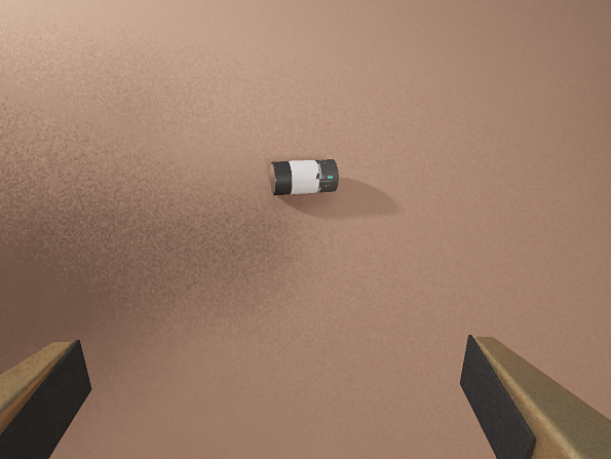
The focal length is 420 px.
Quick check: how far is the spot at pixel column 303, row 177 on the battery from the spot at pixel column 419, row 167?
0.12 m.
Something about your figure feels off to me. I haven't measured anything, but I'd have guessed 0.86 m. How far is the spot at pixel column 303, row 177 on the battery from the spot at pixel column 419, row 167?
0.12 m.
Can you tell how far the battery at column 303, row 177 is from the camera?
0.32 m.
